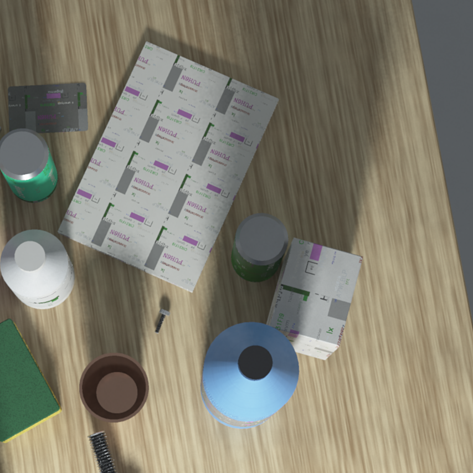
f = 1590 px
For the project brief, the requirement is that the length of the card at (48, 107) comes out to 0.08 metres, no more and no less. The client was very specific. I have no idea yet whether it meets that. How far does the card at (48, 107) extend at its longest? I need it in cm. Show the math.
Depth ~ 174.2 cm
Edge pixels: (8, 110), (87, 106)
Size in pixels = sqrt((87 - 8)**2 + (110 - 106)**2) = 79 px
Real size = depth * size in pixels / focal length = 174.2 * 79 / 1590 = 8.7 cm
